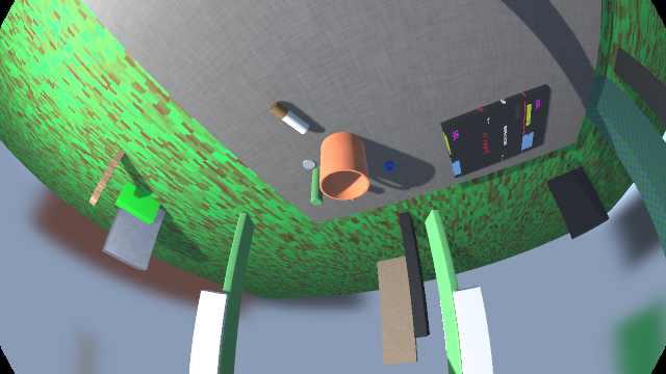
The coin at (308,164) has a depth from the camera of 17 inches.
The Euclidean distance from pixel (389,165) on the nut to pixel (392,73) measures 7.2 inches.
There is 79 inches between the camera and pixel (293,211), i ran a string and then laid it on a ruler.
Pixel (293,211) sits 79 inches from the camera.
